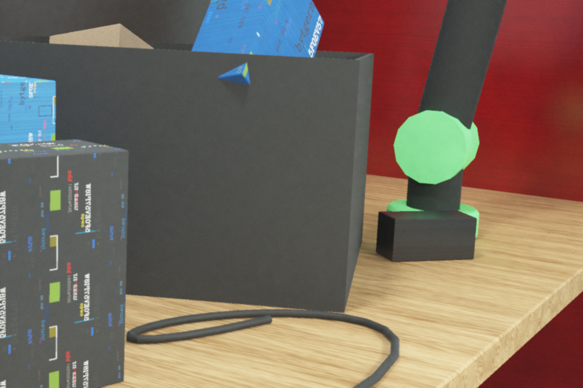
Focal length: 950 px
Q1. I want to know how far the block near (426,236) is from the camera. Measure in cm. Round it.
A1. 103 cm

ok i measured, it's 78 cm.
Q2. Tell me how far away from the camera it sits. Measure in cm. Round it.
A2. 78 cm

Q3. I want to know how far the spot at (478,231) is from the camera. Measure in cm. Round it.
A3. 92 cm

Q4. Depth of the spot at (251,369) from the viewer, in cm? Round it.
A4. 52 cm

